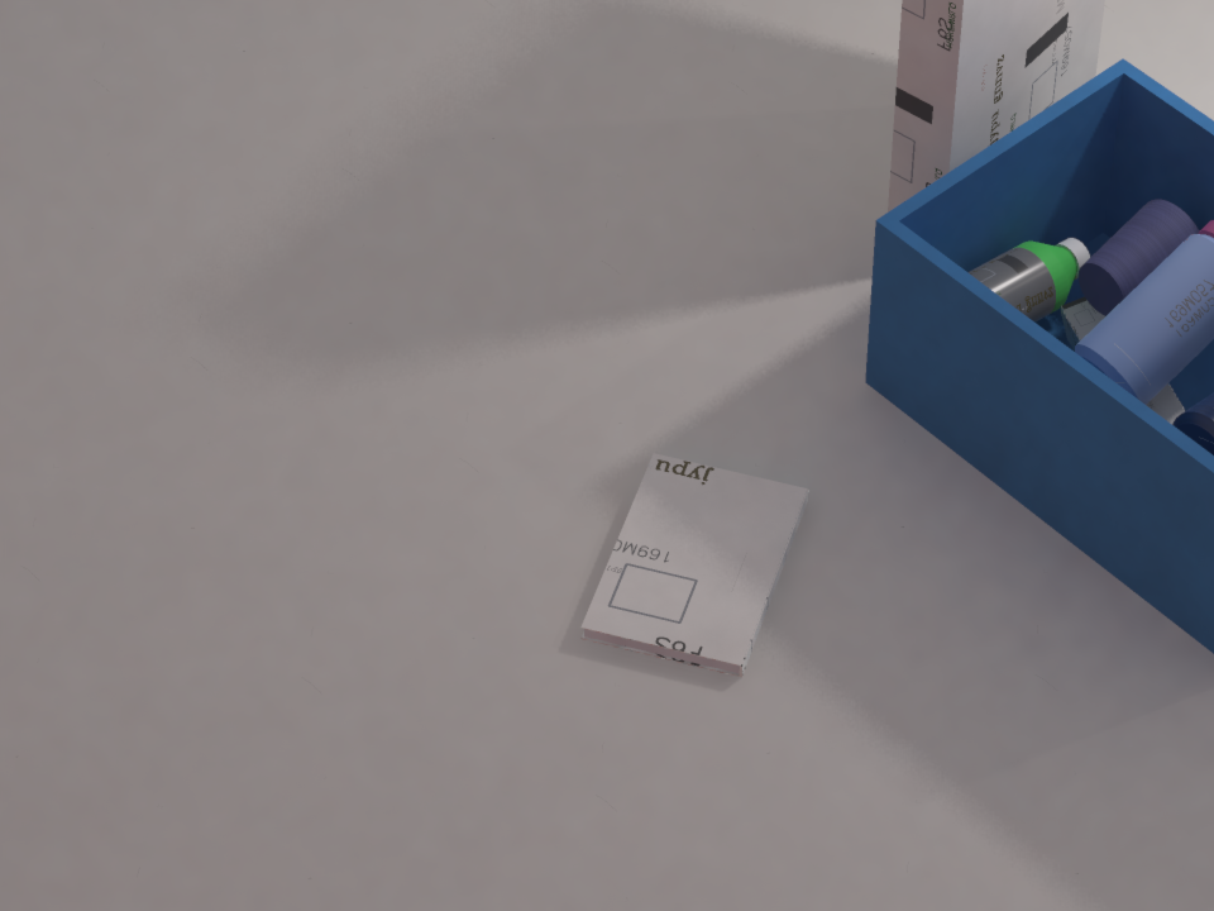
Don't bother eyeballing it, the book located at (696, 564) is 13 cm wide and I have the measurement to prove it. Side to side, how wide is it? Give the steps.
Real size = 13.0 cm, as given
Answer: 13.0 cm
